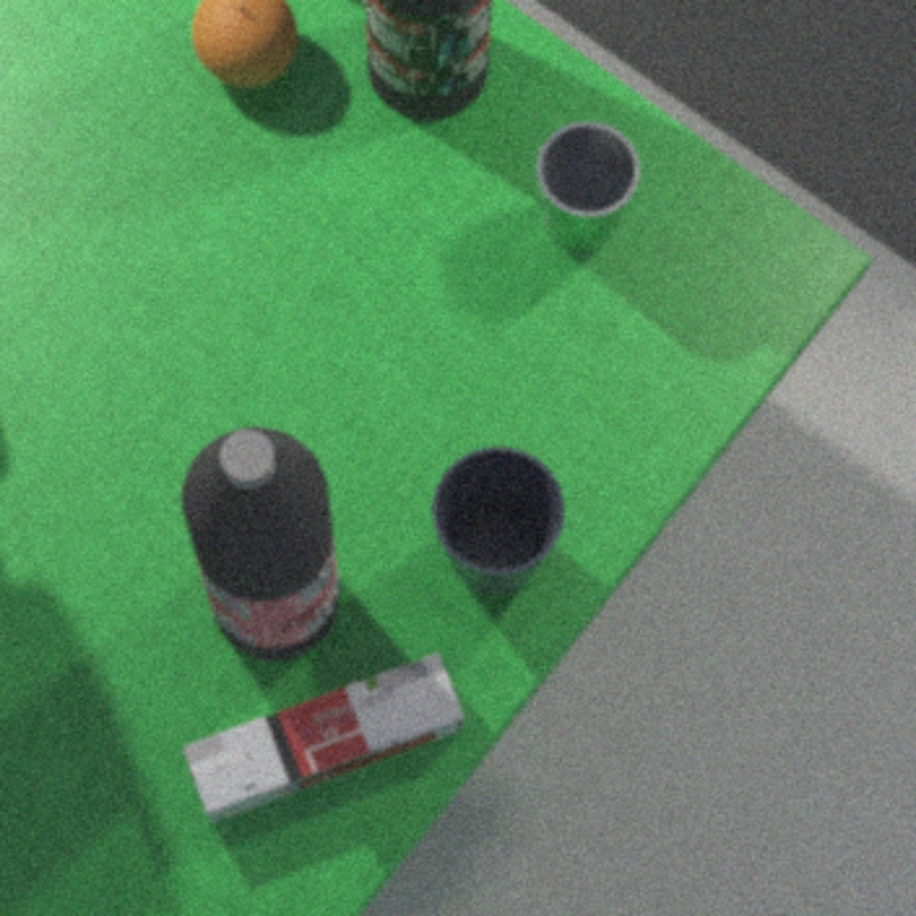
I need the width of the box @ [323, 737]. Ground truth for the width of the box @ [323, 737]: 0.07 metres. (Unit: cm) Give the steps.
Actual span = 7.0 cm, as given
So the width is 7.0 cm.
